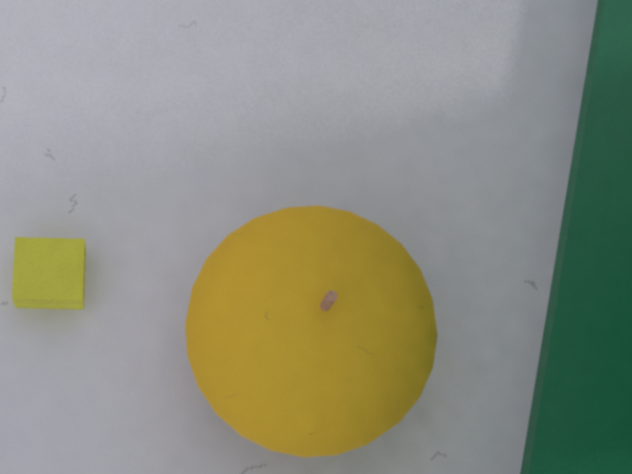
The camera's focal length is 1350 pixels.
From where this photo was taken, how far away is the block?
355 millimeters
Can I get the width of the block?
19 millimeters
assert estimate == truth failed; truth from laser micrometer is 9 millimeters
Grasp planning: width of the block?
9 millimeters
